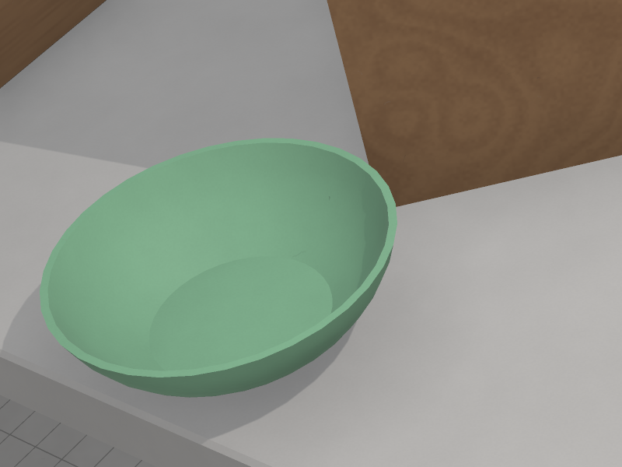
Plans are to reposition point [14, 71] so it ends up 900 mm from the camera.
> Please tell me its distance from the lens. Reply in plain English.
The depth is 769 mm.
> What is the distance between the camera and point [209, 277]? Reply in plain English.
Point [209, 277] sits about 611 mm away.
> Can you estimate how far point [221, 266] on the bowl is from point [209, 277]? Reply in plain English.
Estimated: 7 mm.
